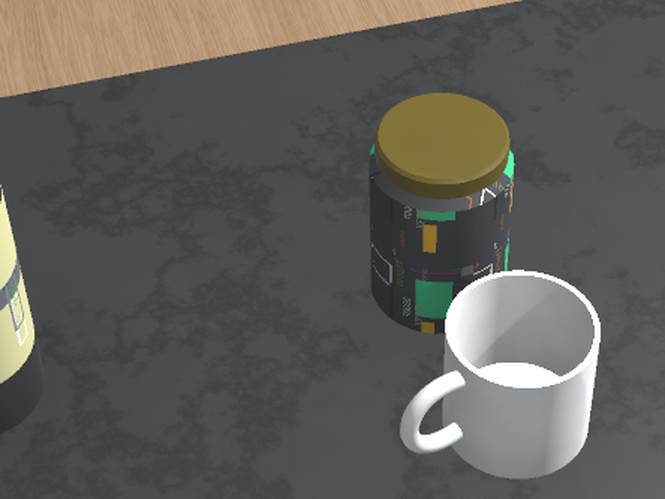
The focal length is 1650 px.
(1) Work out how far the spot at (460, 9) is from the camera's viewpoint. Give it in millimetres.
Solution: ~2440 mm
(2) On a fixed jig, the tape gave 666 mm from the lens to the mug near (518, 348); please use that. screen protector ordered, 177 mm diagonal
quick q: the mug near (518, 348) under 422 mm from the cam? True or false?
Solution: false
